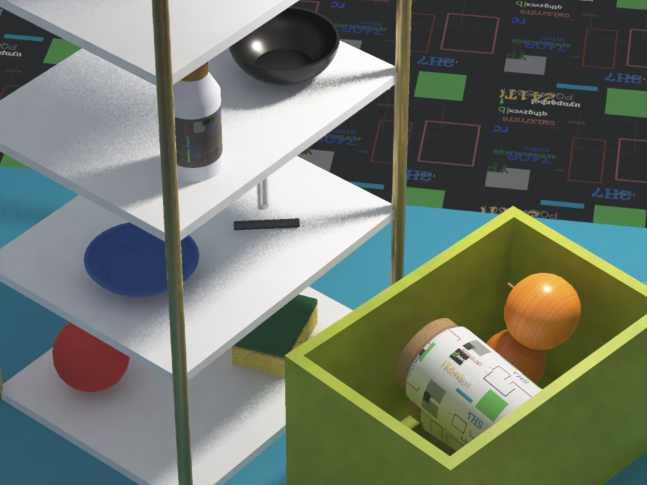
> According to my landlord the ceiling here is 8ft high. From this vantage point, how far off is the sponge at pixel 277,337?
About 7.6ft.
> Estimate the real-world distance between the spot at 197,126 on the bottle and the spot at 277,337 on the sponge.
About 1.2ft.
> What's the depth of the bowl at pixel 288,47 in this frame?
About 7.2ft.
